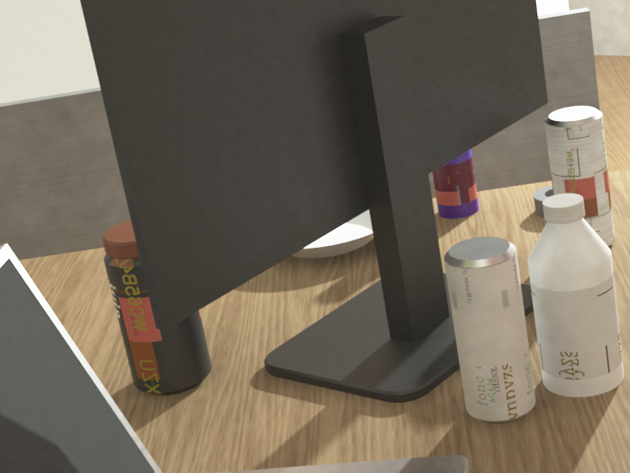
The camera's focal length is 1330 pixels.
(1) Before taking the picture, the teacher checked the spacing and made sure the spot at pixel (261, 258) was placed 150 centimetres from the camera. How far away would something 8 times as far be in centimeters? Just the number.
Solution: 1200
